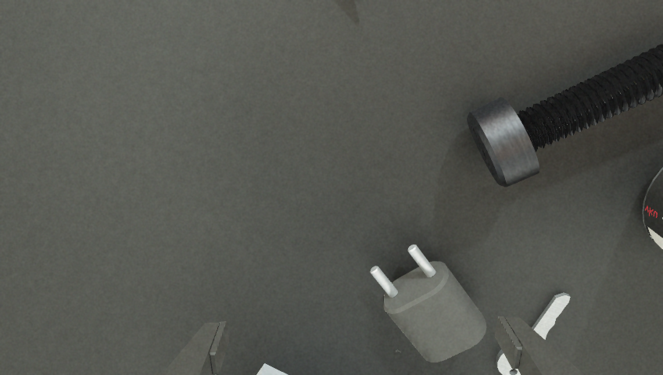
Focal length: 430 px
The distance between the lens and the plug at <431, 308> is 174 millimeters.
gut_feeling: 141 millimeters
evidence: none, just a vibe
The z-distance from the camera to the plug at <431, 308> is 174 millimeters.
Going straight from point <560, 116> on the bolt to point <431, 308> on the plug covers 88 millimeters.
